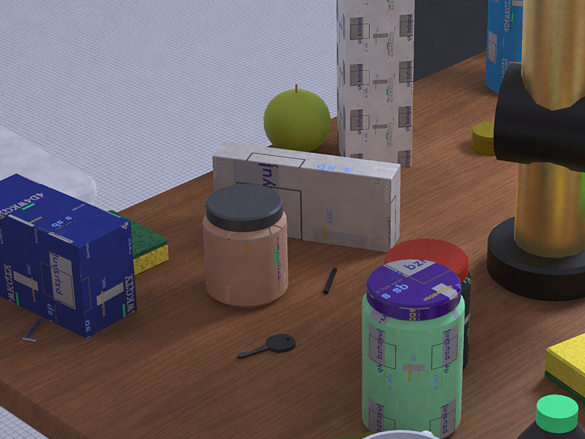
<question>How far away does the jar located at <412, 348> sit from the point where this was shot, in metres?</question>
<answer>1.31 meters</answer>
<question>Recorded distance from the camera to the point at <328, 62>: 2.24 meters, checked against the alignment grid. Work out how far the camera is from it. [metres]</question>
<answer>2.24 meters</answer>
